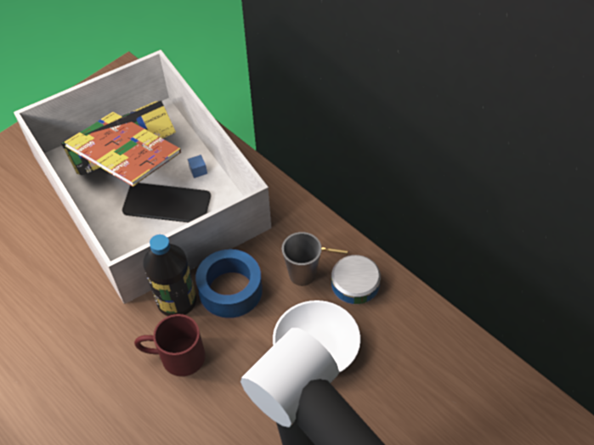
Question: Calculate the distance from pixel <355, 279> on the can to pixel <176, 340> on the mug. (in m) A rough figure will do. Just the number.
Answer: 0.3

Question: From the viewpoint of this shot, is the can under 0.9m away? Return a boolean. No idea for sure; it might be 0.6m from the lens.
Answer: false

